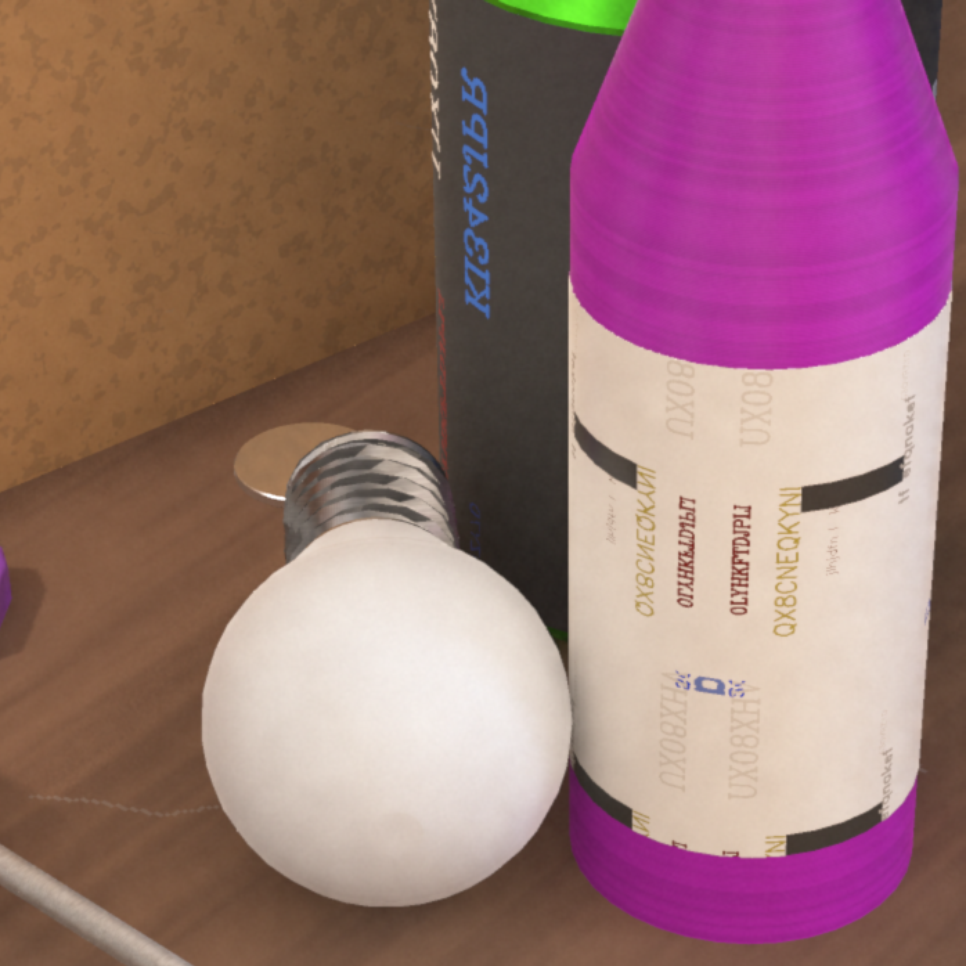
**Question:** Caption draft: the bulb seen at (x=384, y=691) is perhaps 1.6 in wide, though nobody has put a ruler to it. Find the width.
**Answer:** 1.9 in.

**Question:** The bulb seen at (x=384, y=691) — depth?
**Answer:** 17.4 in.

